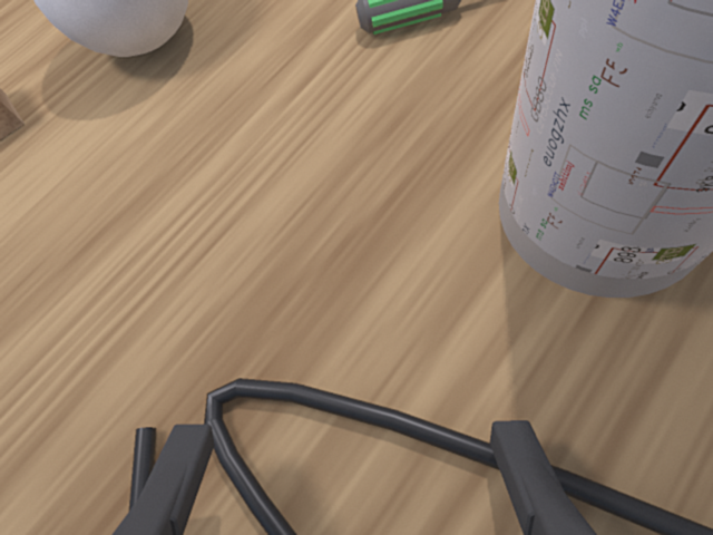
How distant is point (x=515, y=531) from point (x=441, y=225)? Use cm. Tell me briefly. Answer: Roughly 9.8 centimeters in a straight line.
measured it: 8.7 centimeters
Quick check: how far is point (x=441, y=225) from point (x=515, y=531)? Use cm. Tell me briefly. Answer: 8.7 centimeters, going by the figure you gave.
